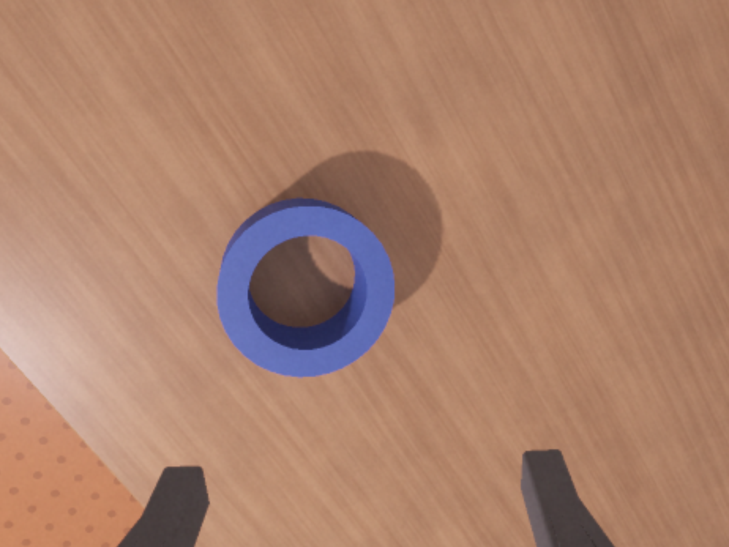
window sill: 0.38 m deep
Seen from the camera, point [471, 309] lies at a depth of 0.469 m.
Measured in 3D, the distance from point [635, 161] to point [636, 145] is 0.012 m.
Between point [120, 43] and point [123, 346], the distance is 0.199 m.
